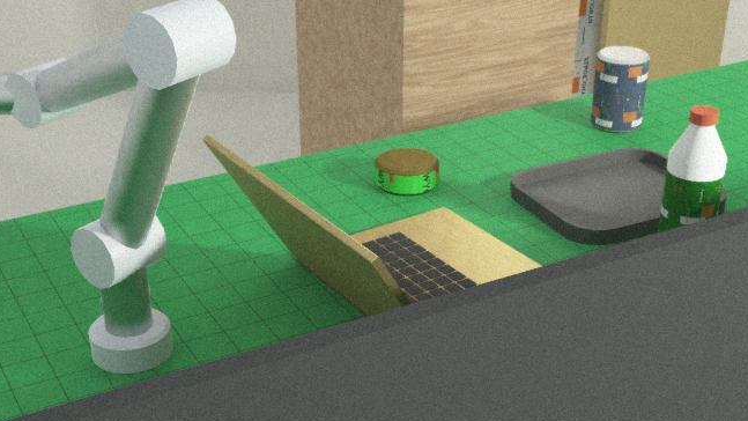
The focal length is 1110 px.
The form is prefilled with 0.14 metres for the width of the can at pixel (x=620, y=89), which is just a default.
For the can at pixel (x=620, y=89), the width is 0.07 metres.
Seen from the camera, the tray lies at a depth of 1.44 metres.
